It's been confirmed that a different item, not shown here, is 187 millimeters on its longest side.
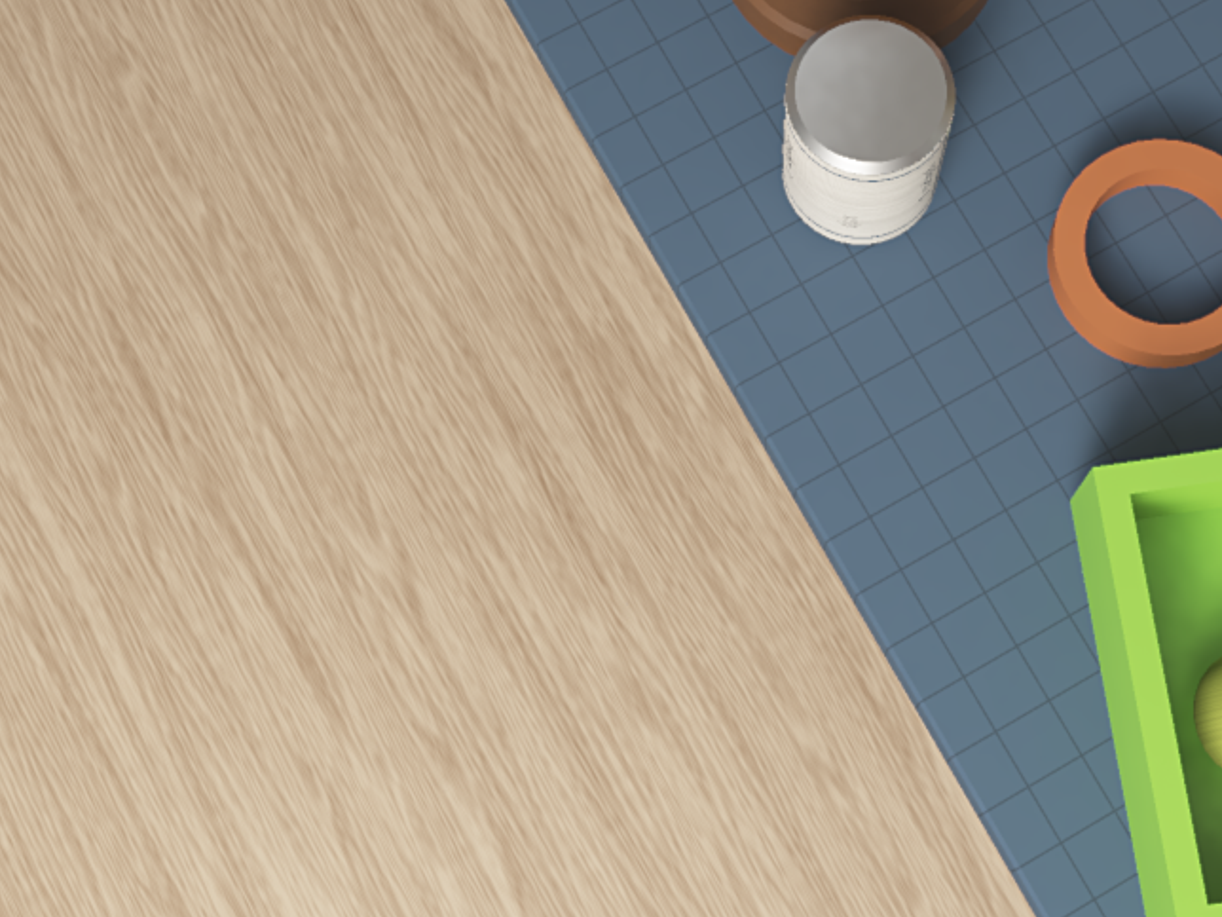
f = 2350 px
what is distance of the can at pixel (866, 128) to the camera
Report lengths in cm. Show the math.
Physical span ≈ 7.0 cm
Edge pixels: (783, 126), (946, 133)
Span in the image = sqrt((946 - 783)^2 + (133 - 126)^2) = 163 px
Depth = focal length * physical span / span in the image = 2350 * 7.0 / 163 = 100.9 cm
